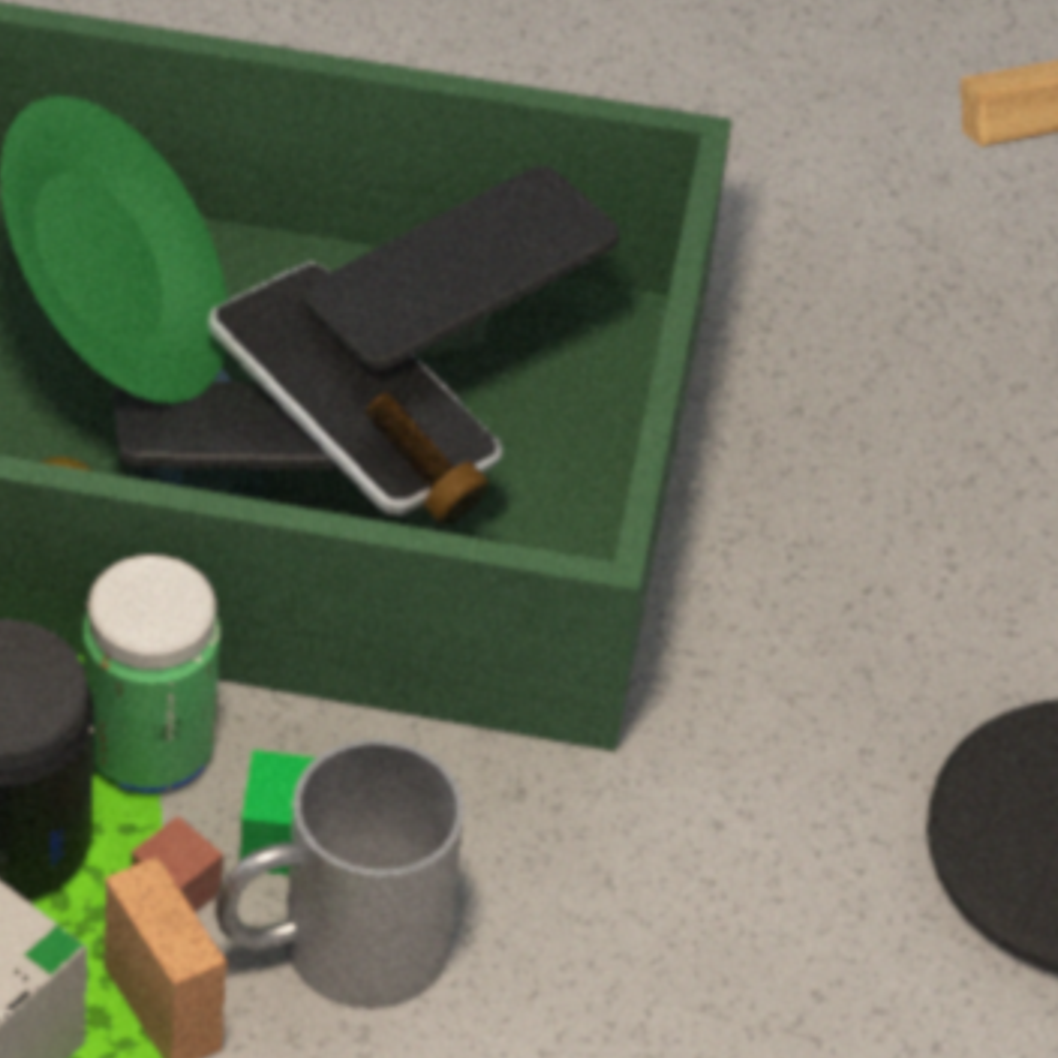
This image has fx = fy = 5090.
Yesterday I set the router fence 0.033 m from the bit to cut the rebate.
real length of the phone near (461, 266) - 0.14 m
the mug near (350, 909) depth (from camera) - 2.22 m
